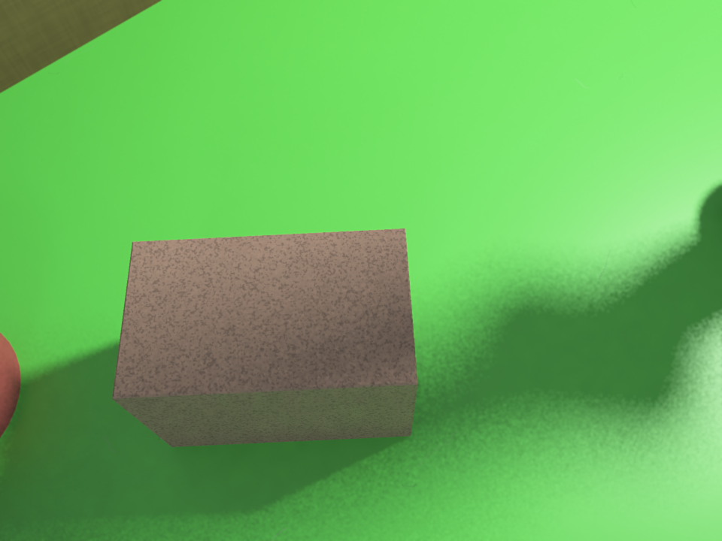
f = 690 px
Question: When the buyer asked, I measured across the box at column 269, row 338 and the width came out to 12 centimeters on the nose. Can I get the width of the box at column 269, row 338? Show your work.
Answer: True span ≈ 12.0 cm (as stated)
Answer: 12.0 cm
